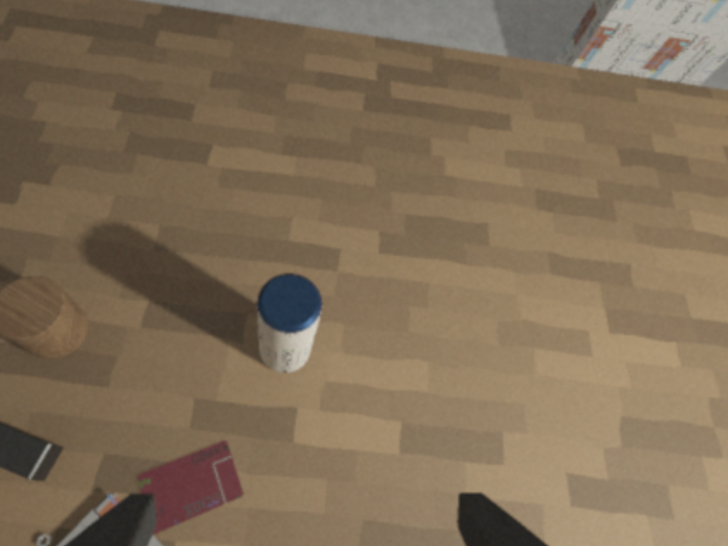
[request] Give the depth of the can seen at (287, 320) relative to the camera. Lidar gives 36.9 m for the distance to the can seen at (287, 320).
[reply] It looks closer to 36.9 cm, so I'd double-check that 36.9 m.
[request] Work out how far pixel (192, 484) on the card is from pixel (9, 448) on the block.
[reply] About 16 cm.
